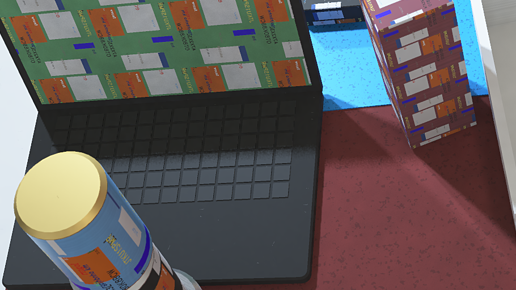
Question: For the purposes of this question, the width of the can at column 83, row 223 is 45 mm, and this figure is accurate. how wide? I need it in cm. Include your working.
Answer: Real size = 4.5 cm (your figure)
No estimate is needed, so the answer is 4.5 cm.
